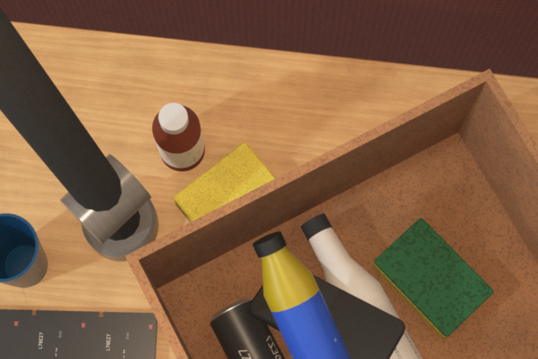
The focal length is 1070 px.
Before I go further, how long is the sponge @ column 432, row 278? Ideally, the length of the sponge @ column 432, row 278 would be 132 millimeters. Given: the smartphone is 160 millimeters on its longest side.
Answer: Approximately 110 millimeters.
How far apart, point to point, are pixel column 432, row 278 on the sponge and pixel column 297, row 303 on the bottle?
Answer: Approximately 203 millimeters.
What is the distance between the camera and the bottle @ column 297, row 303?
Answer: Approximately 1005 millimeters.
